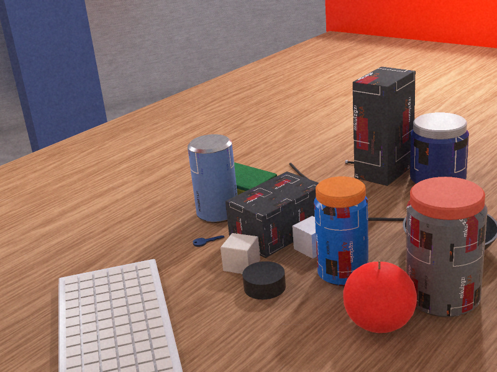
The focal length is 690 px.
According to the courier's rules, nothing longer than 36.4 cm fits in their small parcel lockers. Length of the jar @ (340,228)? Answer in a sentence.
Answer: It measures roughly 13.6 cm.
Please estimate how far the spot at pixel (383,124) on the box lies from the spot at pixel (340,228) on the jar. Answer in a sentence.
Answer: It's about 29.8 cm.
